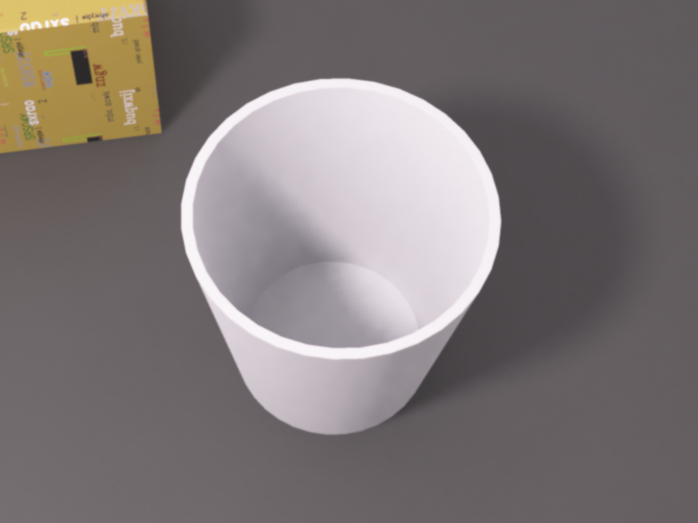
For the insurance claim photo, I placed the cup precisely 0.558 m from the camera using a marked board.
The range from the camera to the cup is 0.558 m.
